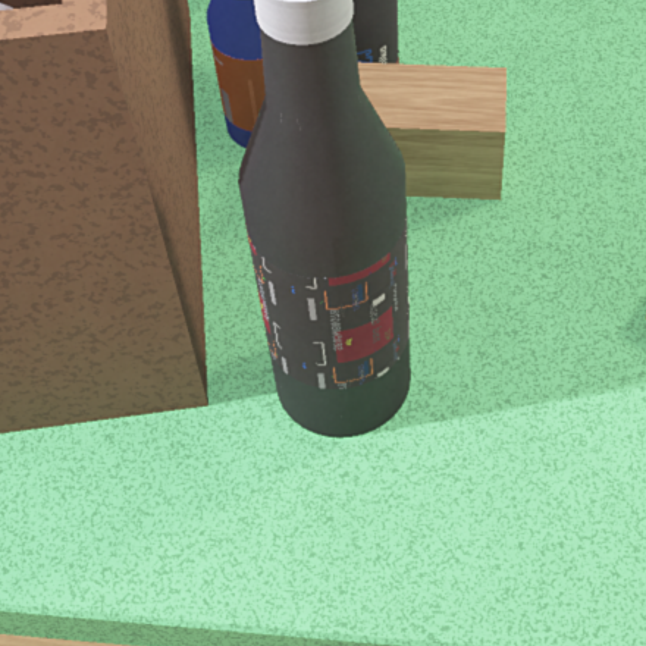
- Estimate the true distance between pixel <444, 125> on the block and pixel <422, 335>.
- 3.9in
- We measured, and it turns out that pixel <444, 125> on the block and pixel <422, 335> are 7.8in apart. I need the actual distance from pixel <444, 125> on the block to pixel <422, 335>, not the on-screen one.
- 7.8in
